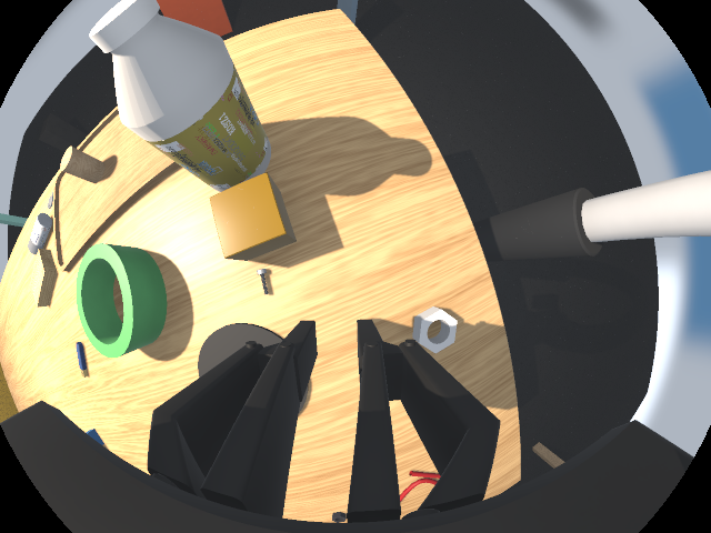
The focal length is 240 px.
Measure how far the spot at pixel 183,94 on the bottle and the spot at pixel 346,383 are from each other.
22.4 cm.
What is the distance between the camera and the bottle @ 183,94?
6.7 cm.
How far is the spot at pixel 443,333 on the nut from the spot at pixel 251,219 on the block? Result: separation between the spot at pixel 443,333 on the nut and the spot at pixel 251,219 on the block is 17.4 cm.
17.4 cm.
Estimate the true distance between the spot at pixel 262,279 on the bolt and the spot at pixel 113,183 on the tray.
23.1 cm.
